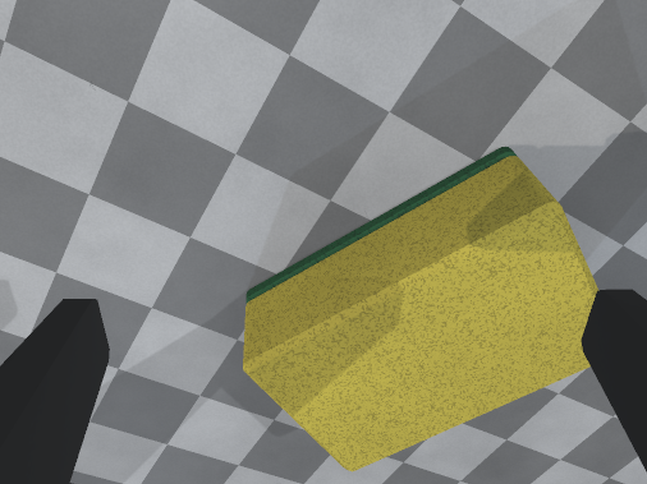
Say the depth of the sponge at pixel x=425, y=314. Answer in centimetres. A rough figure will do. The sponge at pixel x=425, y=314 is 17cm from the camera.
17
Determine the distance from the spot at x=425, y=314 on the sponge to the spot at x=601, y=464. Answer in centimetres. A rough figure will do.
18
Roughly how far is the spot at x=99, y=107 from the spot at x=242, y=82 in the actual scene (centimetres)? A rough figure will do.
4
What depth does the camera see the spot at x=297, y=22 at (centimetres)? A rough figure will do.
16
